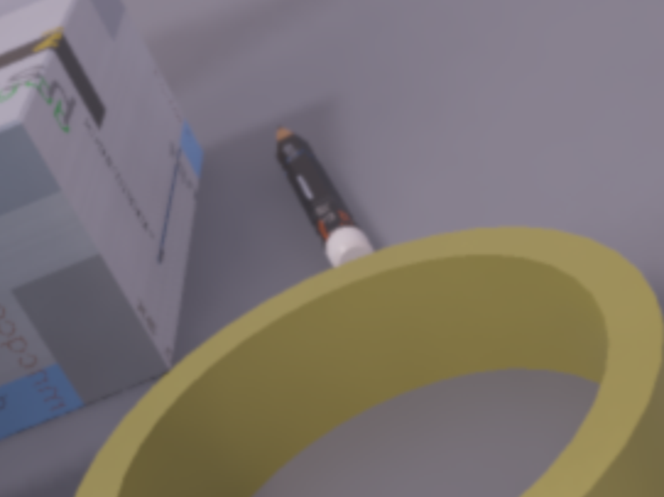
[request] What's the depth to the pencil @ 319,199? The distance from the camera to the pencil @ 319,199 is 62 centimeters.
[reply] The camera depth at the pencil @ 319,199 is 62 centimeters.
